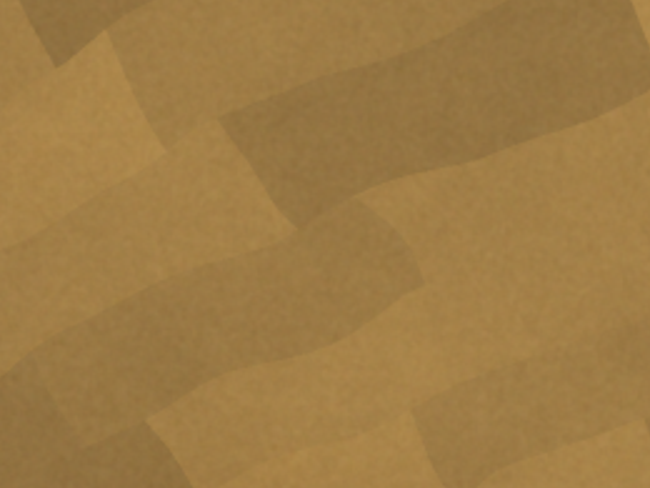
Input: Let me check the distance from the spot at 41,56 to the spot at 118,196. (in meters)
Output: 0.028
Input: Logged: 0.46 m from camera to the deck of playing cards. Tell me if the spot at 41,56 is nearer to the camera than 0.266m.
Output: Yes.
